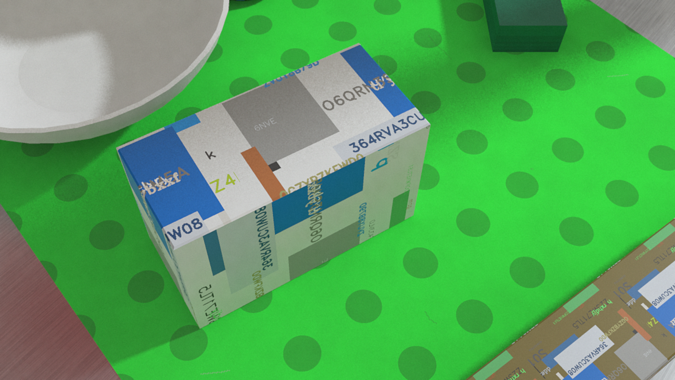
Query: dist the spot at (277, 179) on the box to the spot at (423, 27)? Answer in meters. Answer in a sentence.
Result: As the crow flies, the spot at (277, 179) on the box to the spot at (423, 27) is 0.21 m.
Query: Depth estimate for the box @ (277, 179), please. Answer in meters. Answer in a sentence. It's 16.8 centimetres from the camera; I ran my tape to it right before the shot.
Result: The box @ (277, 179) is at a depth of 0.168 m.
